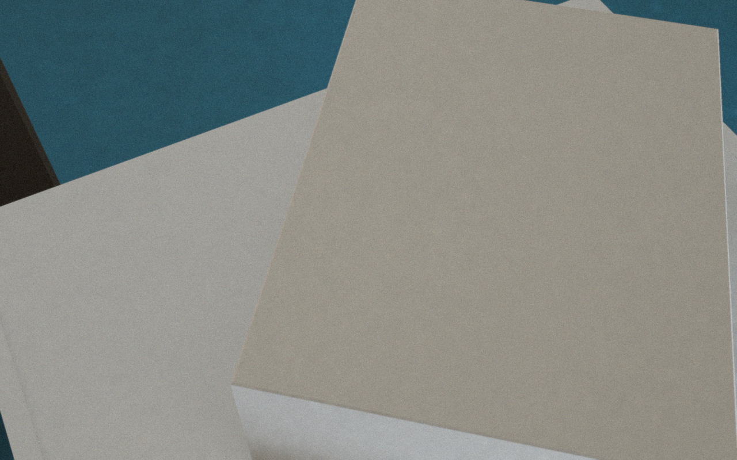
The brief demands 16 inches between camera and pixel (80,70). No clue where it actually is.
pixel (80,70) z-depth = 95.2 inches.
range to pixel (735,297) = 15.6 inches.
